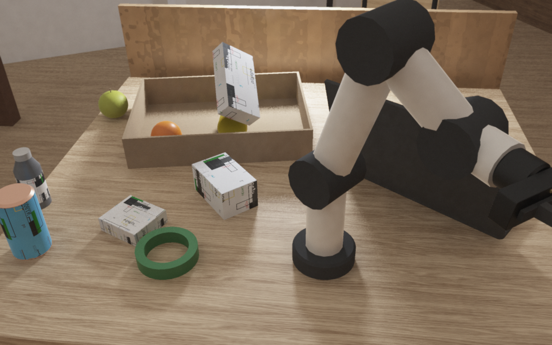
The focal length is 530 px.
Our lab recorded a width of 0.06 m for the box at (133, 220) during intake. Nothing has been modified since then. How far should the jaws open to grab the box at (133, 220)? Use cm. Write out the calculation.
Actual span = 6.0 cm (as stated)
There's nothing to calculate: the width is 6.0 cm.
